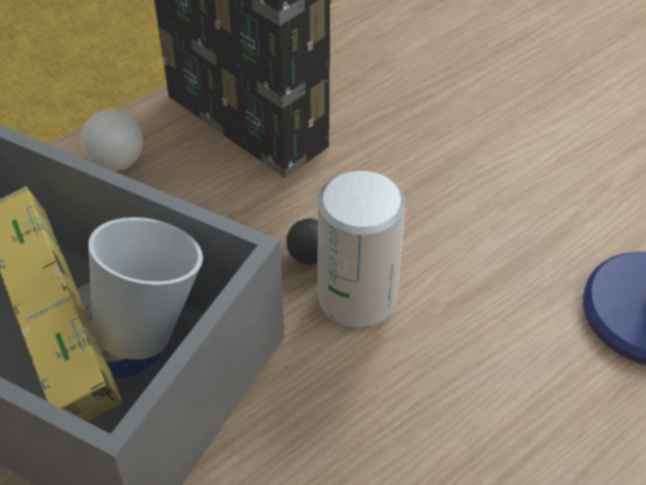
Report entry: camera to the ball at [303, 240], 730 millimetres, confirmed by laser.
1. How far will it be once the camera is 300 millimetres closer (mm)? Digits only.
430
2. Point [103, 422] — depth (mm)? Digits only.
661
